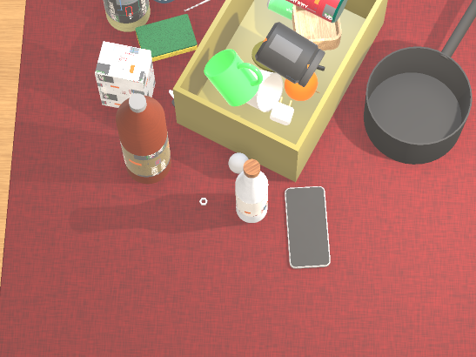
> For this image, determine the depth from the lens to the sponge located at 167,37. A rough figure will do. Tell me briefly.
Depth: 3.1 metres.
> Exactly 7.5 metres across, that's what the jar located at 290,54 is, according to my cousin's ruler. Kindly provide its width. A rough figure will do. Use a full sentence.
Roughly 0.1 metres. The 7.5 metres figure must have the wrong number or unit.
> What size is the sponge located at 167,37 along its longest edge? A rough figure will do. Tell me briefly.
Roughly 0.1 metres.
